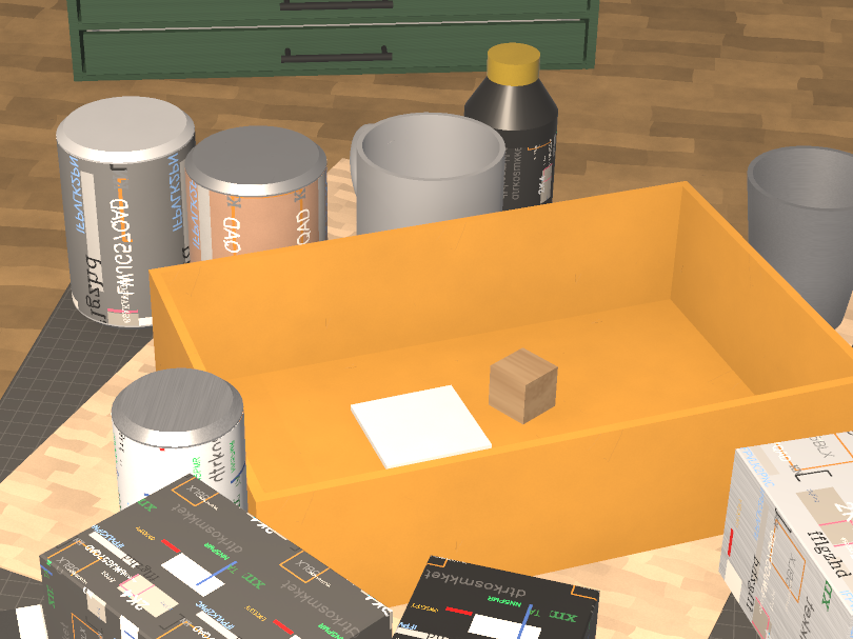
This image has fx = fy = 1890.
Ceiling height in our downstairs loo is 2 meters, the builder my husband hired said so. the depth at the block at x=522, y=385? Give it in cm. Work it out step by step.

Actual size ≈ 3.9 cm
Edge pixels: (489, 368), (554, 403)
Size in the image = √((554 − 489)² + (403 − 368)²) = 74 px
Distance = focal length × actual size / size in the image = 1890 × 3.9 / 74 = 99.6 cm
